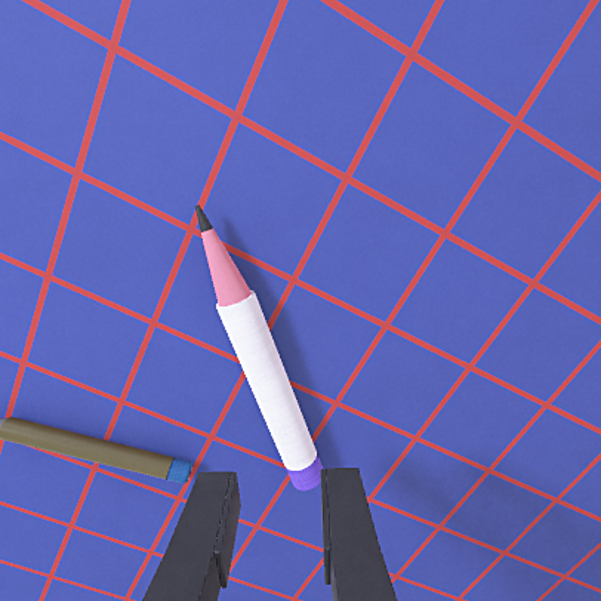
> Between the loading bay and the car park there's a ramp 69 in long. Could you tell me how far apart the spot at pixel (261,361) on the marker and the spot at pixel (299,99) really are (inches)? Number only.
3.7
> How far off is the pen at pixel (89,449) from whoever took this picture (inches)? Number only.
6.9
